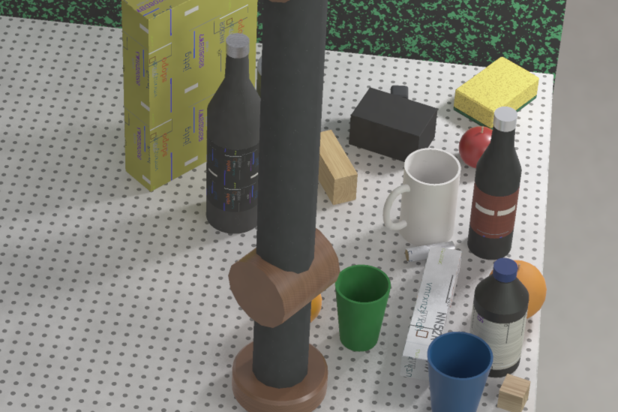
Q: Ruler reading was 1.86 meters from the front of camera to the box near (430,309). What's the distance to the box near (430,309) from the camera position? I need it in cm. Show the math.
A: Distance = 186.0 cm (as stated)
So the depth is 186.0 cm.
